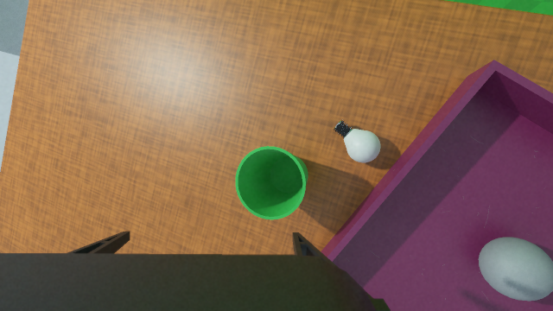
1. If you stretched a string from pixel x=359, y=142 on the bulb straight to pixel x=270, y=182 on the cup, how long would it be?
123 mm
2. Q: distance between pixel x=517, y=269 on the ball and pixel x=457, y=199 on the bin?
79 mm
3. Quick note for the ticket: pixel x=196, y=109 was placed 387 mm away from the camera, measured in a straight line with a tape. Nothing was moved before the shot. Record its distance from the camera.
387 mm
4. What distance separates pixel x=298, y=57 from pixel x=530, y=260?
311 mm
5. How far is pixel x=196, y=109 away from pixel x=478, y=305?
416 mm
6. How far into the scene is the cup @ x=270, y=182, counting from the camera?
352 mm
